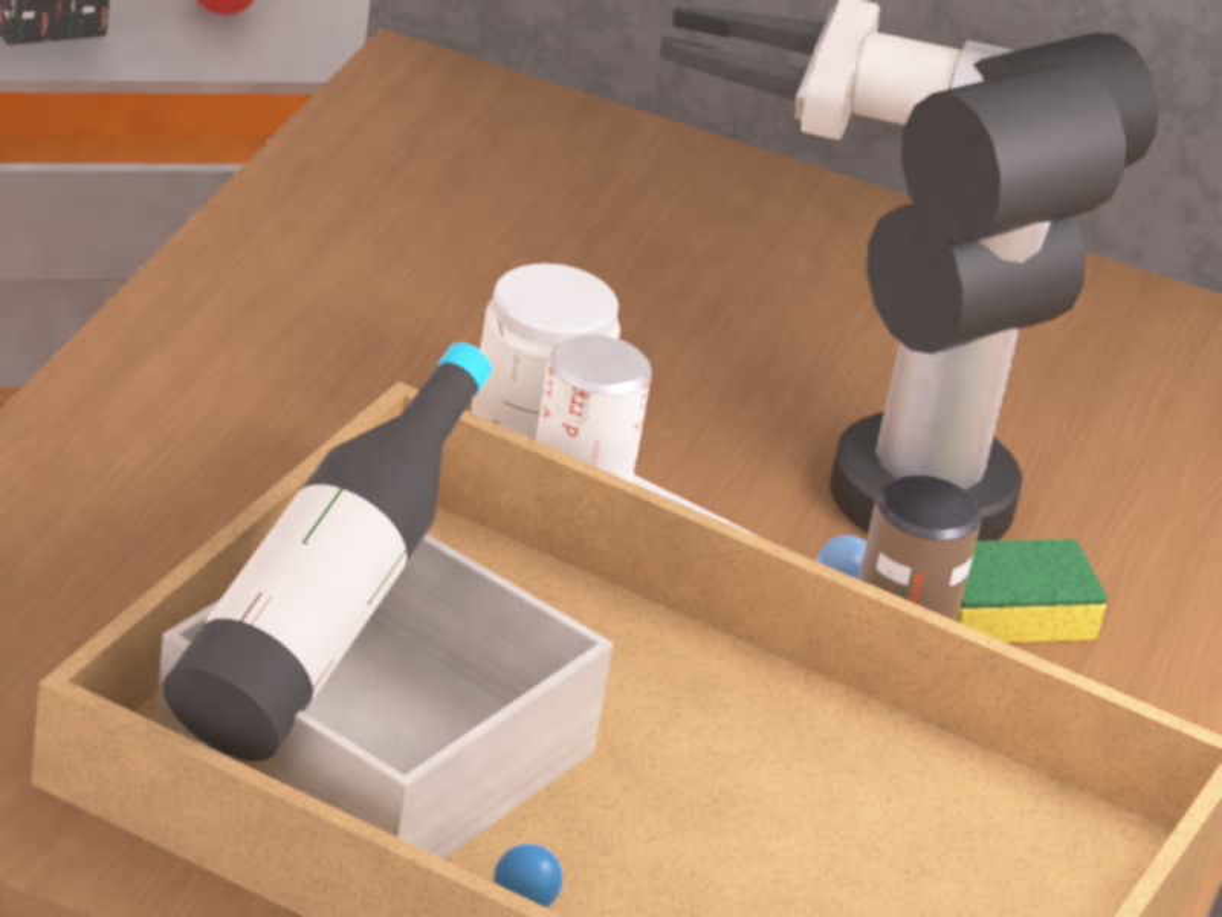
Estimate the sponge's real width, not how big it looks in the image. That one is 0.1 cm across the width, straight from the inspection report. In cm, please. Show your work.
0.1 cm can't be right, so I'll go by the picture.
Distance from the camera: about 252.5 cm
Endpoints: (964, 591), (1103, 591)
Apparent size = 1103 - 964 = 139 px
Focal length: about 3930 px
Actual size = distance from the camera * apparent size / focal length = 252.5 * 139 / 3930 = 8.9 cm
